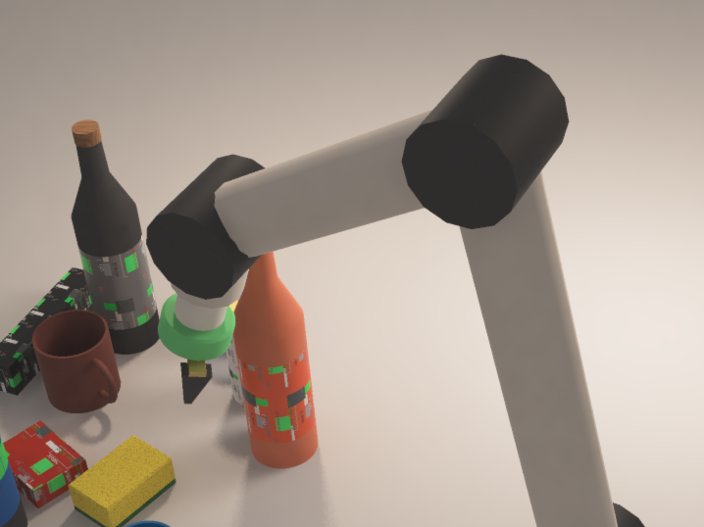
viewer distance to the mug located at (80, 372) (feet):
5.2
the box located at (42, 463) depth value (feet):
5
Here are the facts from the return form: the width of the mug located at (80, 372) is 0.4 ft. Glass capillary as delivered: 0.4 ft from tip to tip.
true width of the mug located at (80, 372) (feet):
0.4
